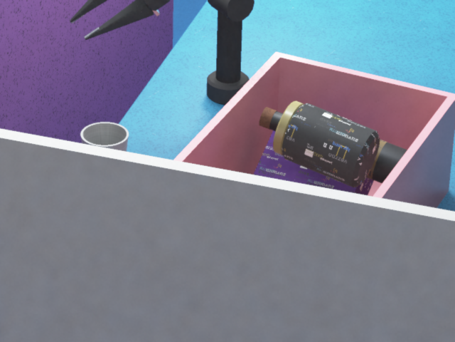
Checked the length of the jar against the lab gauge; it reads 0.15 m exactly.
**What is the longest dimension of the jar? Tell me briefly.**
It's 0.15 m long.

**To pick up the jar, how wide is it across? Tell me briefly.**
0.09 m

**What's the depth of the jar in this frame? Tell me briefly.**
2.8 m from the camera.

